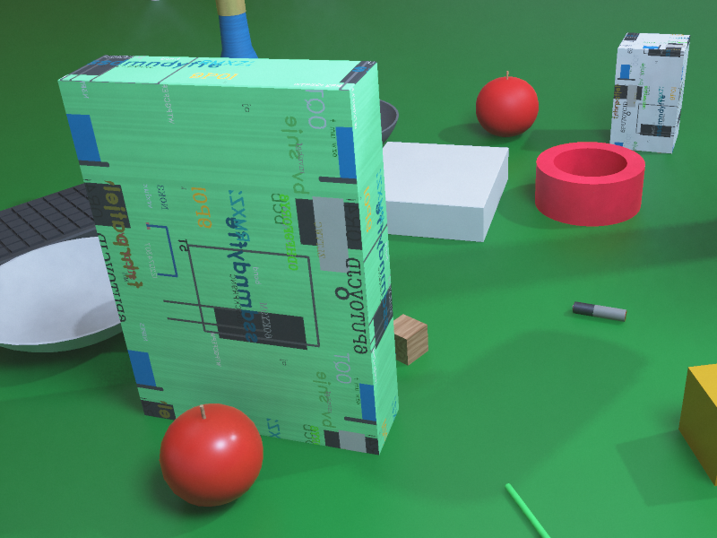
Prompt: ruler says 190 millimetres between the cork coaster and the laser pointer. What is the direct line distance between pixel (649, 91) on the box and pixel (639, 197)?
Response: 177 millimetres

